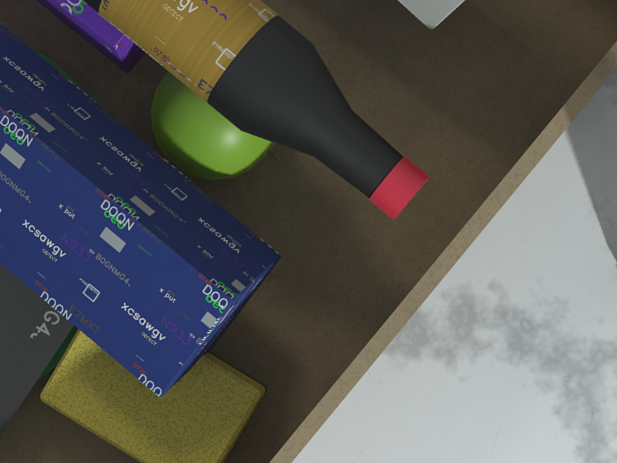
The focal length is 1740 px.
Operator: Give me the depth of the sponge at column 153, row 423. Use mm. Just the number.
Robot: 962
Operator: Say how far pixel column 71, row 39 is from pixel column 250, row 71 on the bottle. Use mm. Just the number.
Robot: 180
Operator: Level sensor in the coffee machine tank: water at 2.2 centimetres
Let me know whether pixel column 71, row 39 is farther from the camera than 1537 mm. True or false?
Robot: False
